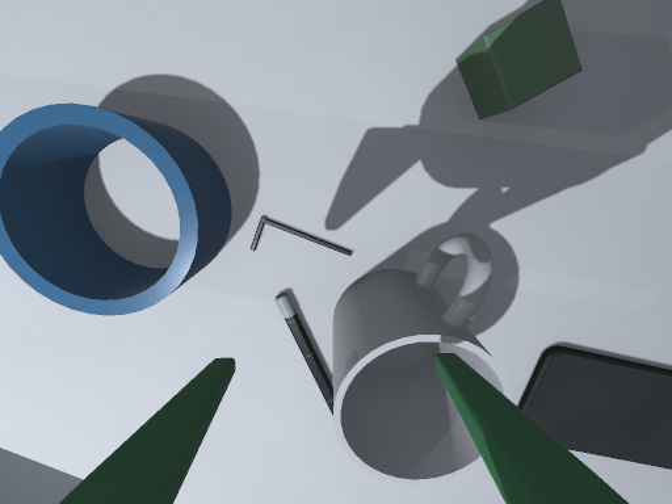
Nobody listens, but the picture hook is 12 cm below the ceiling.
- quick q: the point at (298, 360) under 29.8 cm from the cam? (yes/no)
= yes
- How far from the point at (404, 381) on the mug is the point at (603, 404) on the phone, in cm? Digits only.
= 13.8
